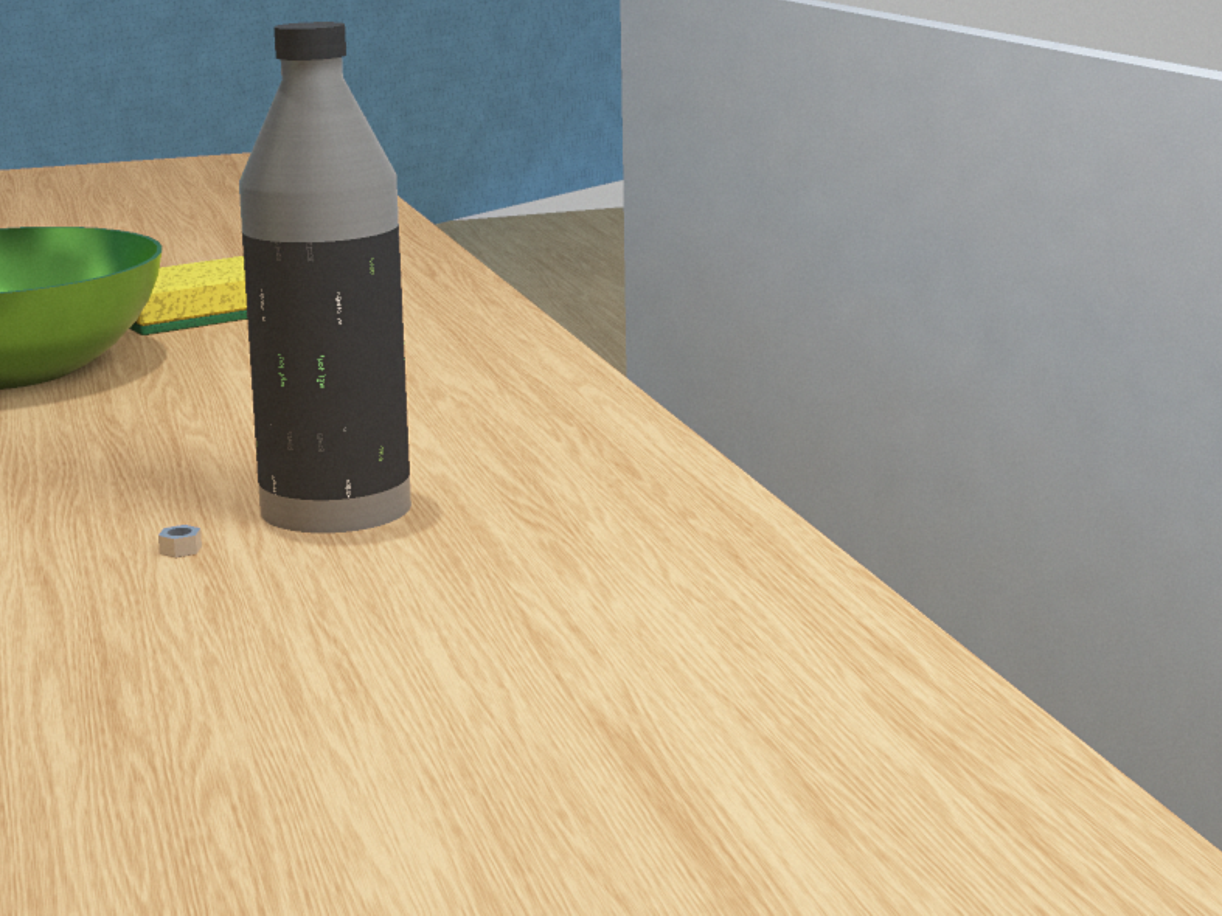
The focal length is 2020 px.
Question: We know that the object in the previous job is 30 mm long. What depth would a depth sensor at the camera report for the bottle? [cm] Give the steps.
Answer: Actual size: about 21.7 cm
Edges: (310, 22), (334, 532)
Size in pixels = sqrt((334 - 310)^2 + (532 - 22)^2) = 511 px
Depth = focal length * actual size / size in pixels = 2020 * 21.7 / 511 = 85.8 cm
